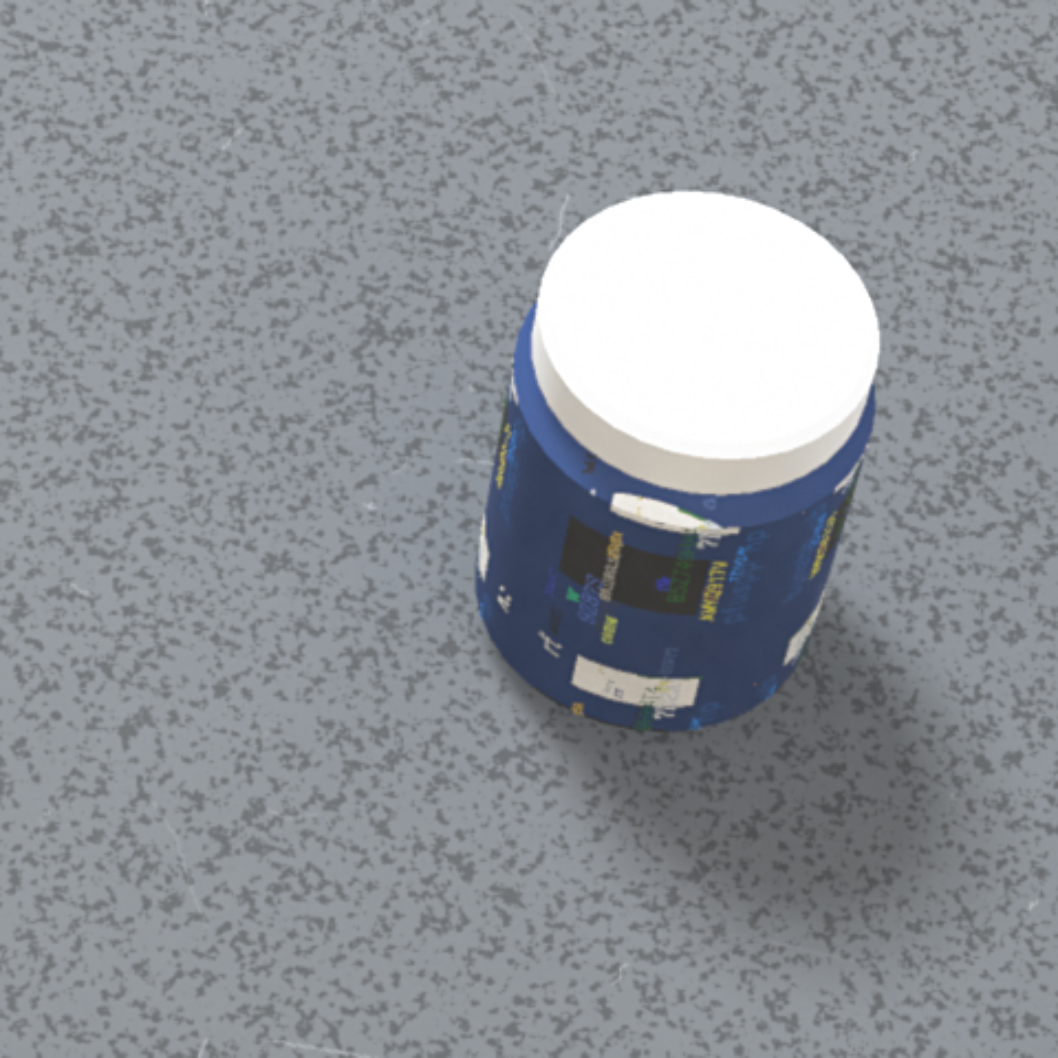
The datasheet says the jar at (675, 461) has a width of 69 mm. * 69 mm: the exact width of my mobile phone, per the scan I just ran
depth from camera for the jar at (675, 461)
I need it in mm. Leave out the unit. 768
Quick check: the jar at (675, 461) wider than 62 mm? Yep
